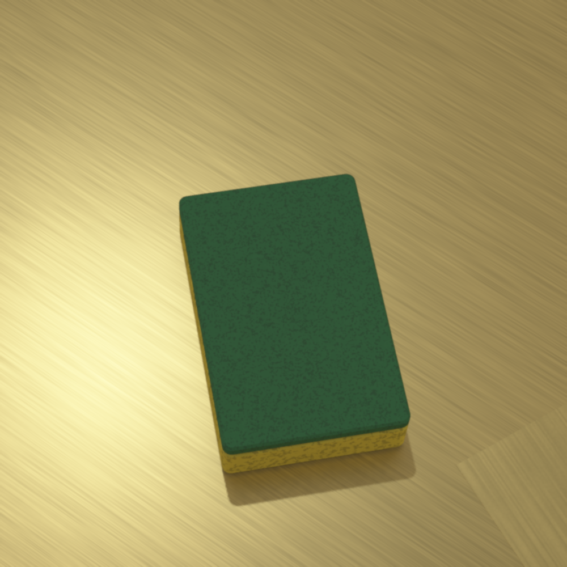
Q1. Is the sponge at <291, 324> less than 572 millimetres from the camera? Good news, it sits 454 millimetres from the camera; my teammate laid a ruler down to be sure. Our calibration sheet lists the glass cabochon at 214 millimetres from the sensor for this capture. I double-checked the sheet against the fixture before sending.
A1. Yes.

